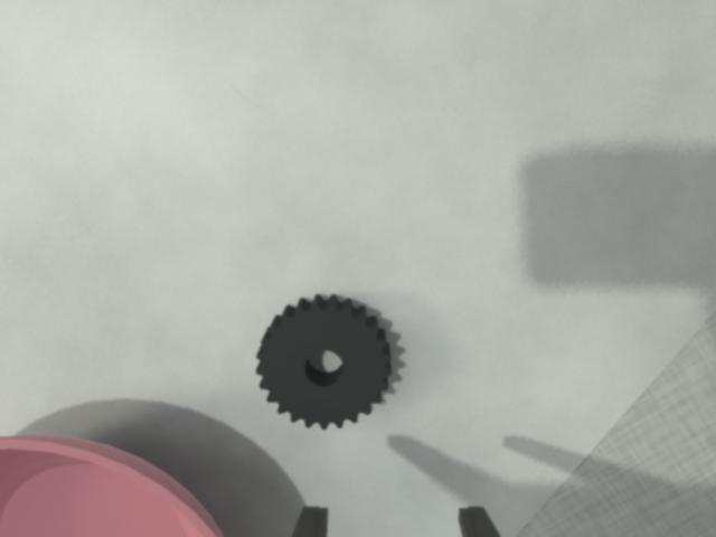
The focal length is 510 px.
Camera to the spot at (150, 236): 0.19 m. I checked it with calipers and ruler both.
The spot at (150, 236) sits 0.19 m from the camera.
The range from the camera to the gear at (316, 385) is 0.191 m.
